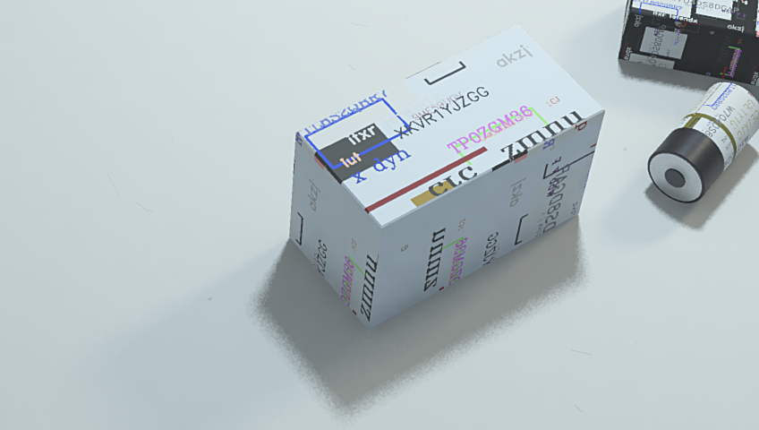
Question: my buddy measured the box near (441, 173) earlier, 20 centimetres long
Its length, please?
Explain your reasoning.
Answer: Physical size ≈ 20.0 cm (from the question)
No estimate is needed, so the answer is 20.0 cm.
